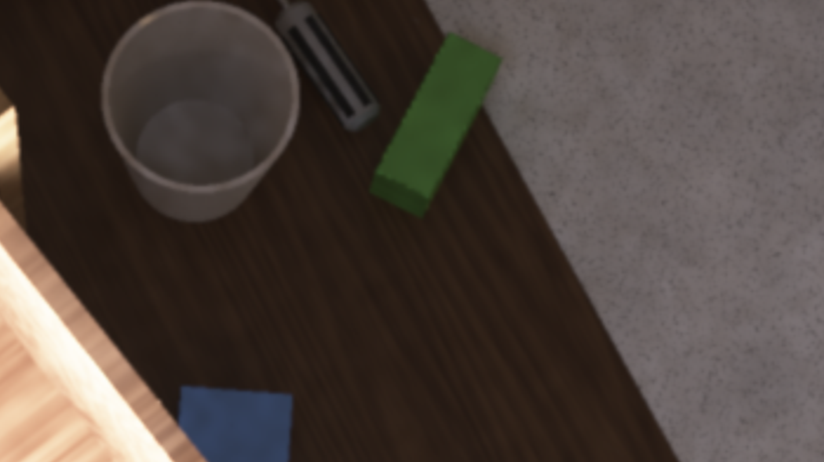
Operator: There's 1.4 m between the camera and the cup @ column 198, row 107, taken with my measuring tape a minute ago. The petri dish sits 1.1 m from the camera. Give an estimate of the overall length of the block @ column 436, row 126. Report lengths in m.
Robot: 0.07 m.
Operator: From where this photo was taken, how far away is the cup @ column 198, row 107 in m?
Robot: 1.4 m.
